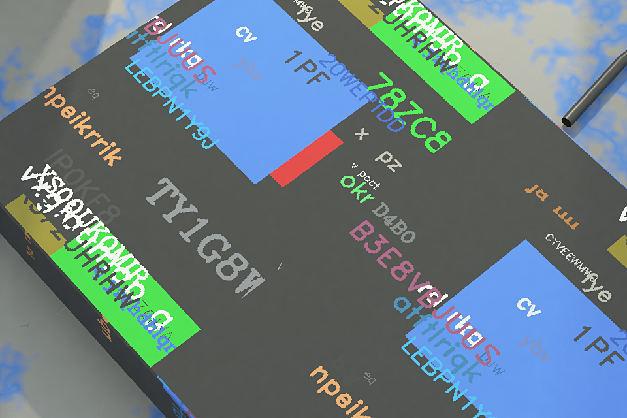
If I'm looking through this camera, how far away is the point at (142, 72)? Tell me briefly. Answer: 63.8 cm, roughly.
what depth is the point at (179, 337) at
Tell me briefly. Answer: Depth: 58.6 cm.
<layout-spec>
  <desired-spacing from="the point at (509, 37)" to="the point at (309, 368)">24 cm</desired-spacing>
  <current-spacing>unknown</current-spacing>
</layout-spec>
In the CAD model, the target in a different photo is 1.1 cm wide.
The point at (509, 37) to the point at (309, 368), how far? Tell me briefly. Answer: Somewhere around 17 cm.
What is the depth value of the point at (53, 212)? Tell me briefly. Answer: Estimated at 60.8 cm.
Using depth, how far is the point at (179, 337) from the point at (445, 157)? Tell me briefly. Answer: Looks like 11.3 cm.
